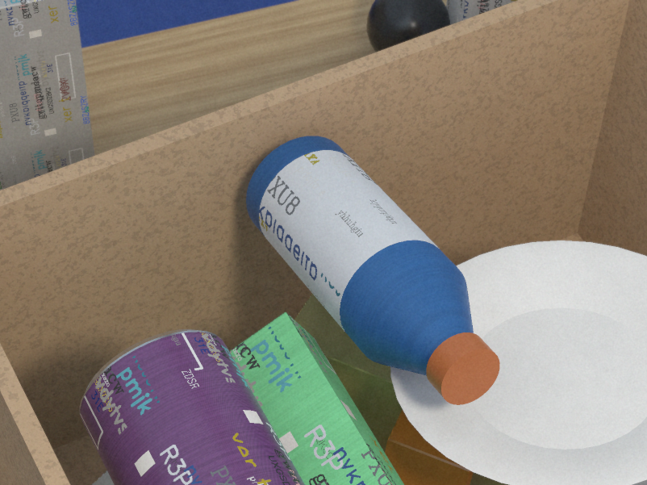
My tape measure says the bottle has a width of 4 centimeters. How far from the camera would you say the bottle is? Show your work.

True span ≈ 4.0 cm (your figure)
Opposite edges: (332, 316), (421, 230)
Span in the image = √((421 - 332)² + (316 - 230)²) = 124 px
Focal length ≈ 1730 px
Distance = focal length × true span / span in the image = 1730 × 4.0 / 124 = 55.8 cm
